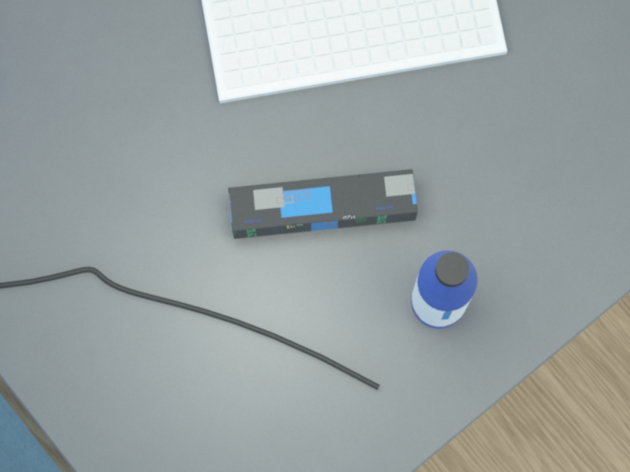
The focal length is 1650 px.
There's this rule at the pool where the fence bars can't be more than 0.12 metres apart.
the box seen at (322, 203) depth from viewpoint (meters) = 1.64
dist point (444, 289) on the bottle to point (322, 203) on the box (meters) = 0.19
